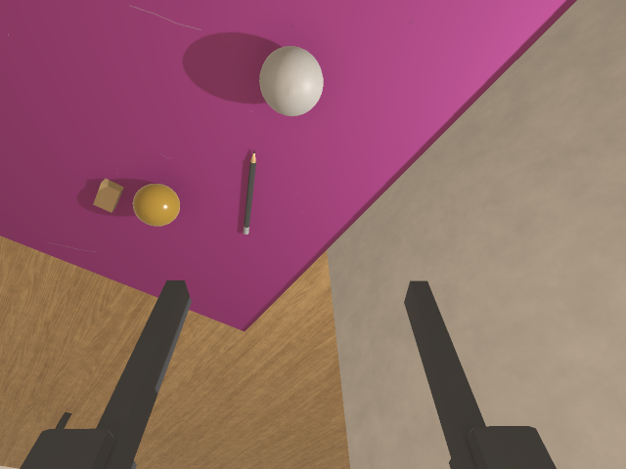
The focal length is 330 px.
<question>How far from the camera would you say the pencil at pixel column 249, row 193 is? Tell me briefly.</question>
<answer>The distance between the lens and the pencil at pixel column 249, row 193 is 17.8 inches.</answer>
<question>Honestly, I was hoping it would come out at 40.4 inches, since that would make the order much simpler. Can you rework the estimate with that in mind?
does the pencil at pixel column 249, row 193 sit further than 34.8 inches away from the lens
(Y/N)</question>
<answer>N</answer>
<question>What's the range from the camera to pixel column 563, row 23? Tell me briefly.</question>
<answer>Relative to the camera, pixel column 563, row 23 sits at a depth of 27.7 inches.</answer>
